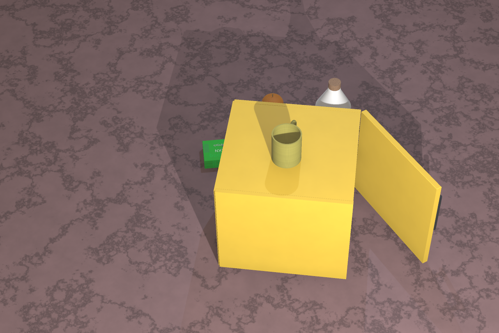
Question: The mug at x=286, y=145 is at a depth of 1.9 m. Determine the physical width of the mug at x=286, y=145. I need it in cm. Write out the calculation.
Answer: Distance = 190.0 cm, as given
Edges: (271, 144), (301, 144)
Size in pixels = 301 - 271 = 30 px
Focal length ≈ 960 px
Physical size = distance * size in pixels / focal length = 190.0 * 30 / 960 = 5.9 cm
